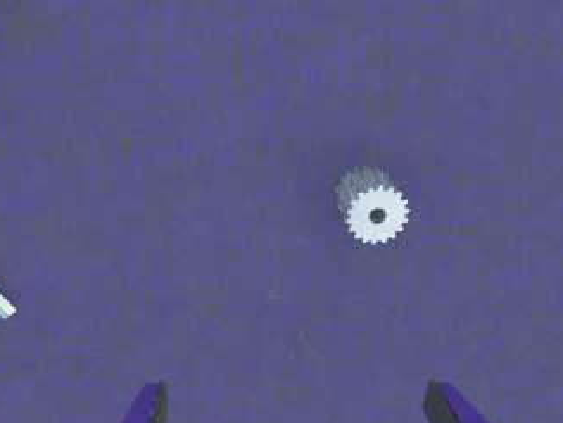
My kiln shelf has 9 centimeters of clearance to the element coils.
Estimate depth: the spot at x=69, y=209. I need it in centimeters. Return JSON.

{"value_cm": 17}

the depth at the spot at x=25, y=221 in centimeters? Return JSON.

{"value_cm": 17}

